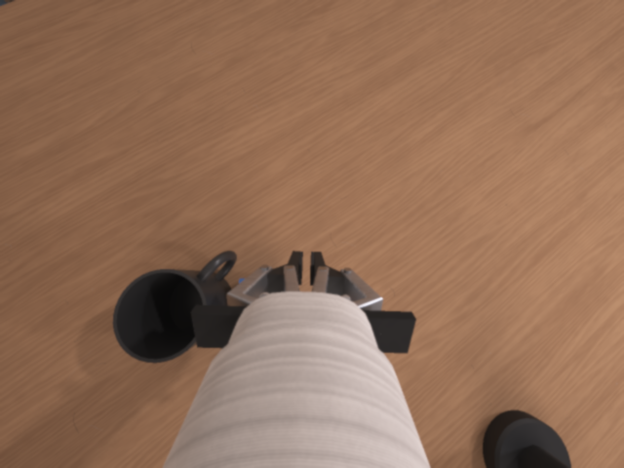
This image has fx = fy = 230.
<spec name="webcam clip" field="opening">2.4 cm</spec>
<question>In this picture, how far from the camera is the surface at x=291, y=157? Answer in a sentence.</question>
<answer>In camera coordinates, the surface at x=291, y=157 has a depth of 32.2 cm.</answer>
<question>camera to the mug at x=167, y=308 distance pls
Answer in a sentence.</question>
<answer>The camera sees the mug at x=167, y=308 at a depth of 26.9 cm.</answer>
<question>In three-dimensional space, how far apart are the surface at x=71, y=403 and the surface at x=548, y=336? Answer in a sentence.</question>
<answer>Measured point to point, the surface at x=71, y=403 and the surface at x=548, y=336 are 57.7 cm apart.</answer>
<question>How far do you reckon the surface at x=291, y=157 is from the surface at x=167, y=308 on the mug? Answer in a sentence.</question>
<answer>The direct distance between the surface at x=167, y=308 on the mug and the surface at x=291, y=157 works out to 24.5 cm.</answer>
